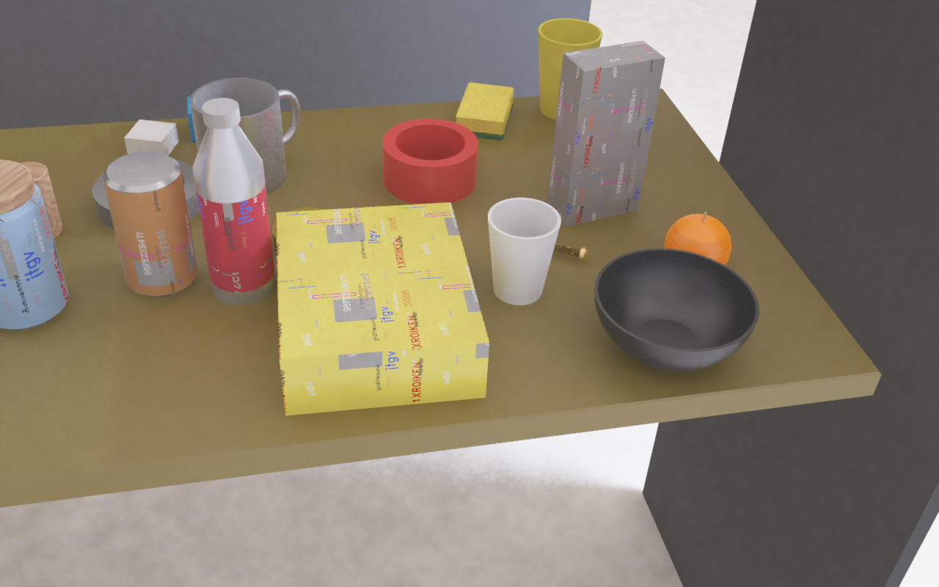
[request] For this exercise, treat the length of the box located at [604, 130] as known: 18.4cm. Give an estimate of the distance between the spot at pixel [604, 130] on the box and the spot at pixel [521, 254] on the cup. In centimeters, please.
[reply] 17.9
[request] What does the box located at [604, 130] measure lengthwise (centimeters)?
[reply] 18.4
